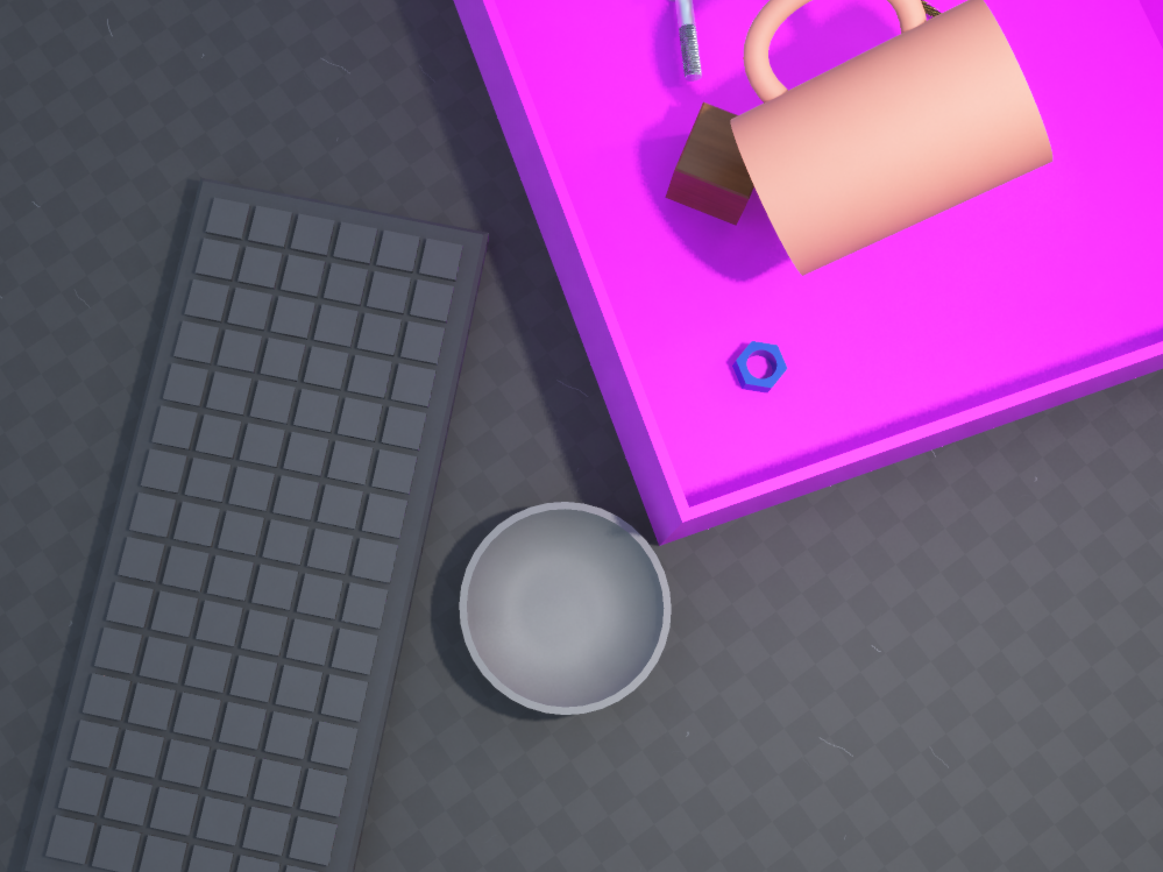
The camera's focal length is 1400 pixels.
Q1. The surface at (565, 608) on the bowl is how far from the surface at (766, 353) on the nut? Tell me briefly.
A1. Close to 140 mm.

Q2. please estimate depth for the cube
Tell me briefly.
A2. Roughly 592 mm from the viewpoint.

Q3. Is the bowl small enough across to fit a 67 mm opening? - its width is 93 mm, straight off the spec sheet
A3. No

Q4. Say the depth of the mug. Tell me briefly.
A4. 560 mm from the camera.

